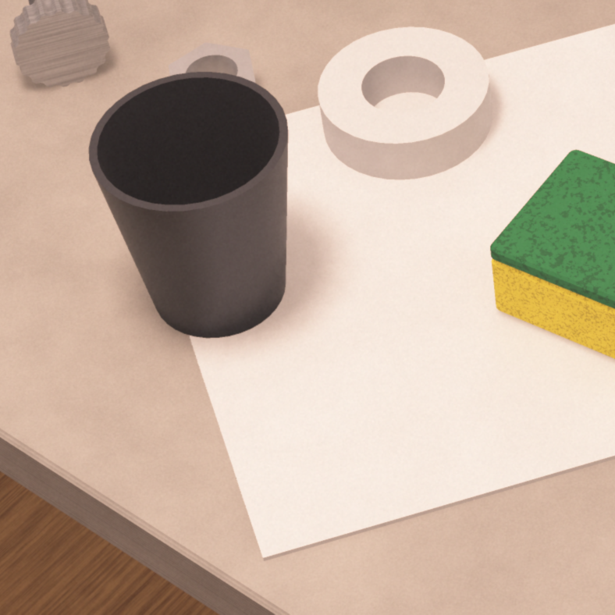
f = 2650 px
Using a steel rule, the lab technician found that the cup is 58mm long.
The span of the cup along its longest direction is 58mm.
